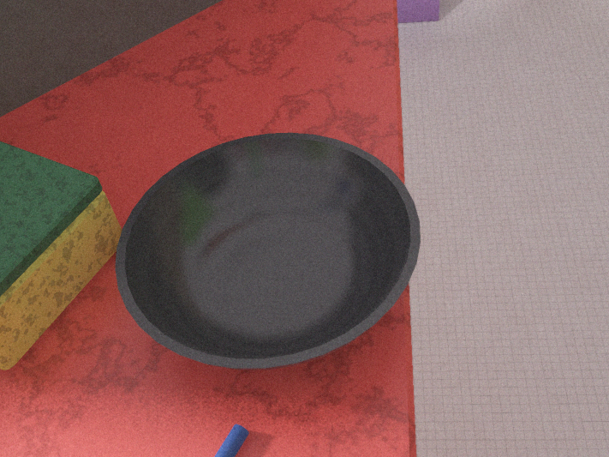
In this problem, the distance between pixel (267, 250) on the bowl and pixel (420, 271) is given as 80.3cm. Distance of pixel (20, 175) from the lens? roughly 20.6cm
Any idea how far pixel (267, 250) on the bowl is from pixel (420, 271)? 80.3cm
